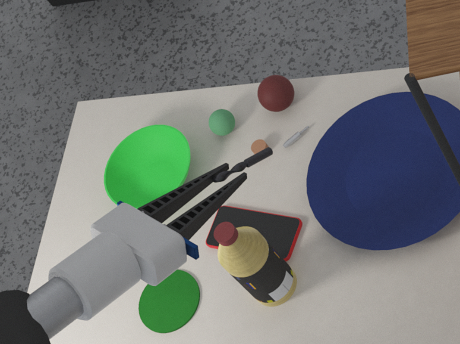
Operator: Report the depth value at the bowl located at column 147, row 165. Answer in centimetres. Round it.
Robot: 177 centimetres.
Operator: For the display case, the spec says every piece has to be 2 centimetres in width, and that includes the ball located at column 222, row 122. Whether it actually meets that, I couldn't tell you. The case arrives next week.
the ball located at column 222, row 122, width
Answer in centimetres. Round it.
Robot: 4 centimetres.
